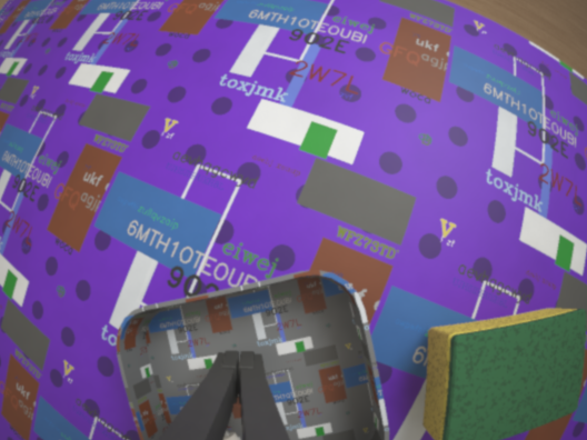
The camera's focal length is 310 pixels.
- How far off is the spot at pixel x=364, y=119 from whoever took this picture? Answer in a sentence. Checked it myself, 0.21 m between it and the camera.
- The answer is 0.21 m.
